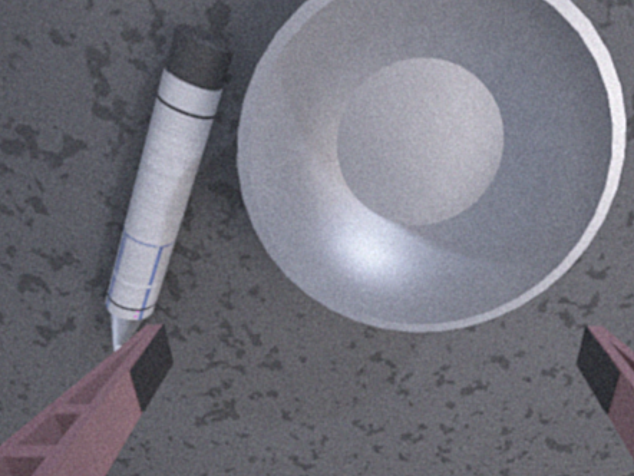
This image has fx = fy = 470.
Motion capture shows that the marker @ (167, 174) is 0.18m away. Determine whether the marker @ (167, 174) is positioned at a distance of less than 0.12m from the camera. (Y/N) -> N
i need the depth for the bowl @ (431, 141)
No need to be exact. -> About 0.18m
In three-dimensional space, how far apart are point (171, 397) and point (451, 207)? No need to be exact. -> About 0.18m
